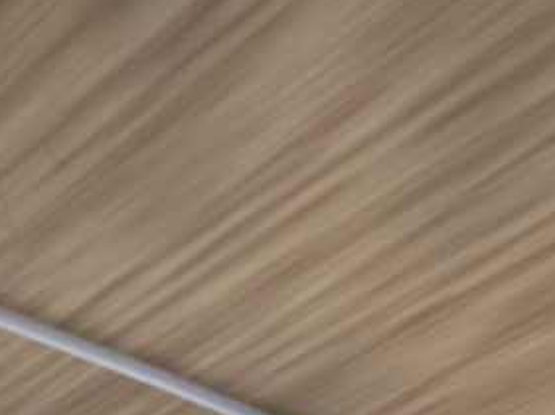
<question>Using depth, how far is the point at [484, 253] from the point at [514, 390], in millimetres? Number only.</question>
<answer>36</answer>
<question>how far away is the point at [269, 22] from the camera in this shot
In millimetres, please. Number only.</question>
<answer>117</answer>
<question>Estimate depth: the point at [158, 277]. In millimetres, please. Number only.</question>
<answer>141</answer>
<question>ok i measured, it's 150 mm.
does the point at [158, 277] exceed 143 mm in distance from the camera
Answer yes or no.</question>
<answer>Yes</answer>
